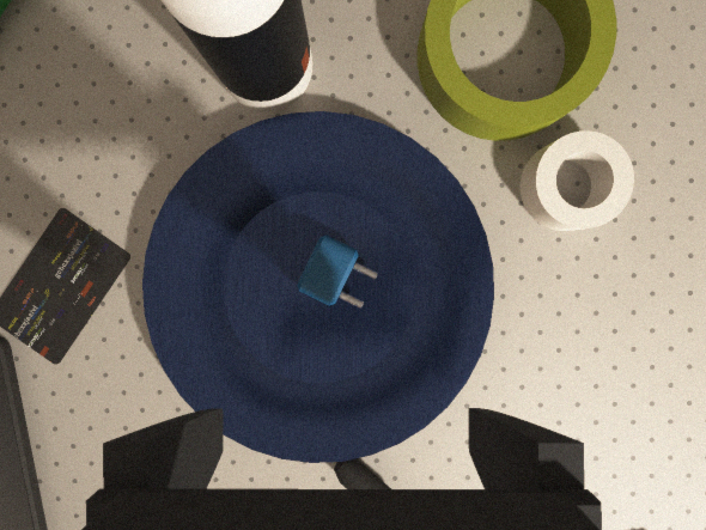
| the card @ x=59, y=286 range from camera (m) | 0.223 |
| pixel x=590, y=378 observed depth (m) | 0.227 |
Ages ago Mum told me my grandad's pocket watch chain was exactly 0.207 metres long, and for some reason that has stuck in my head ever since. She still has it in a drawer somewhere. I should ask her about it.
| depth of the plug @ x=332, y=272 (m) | 0.203 |
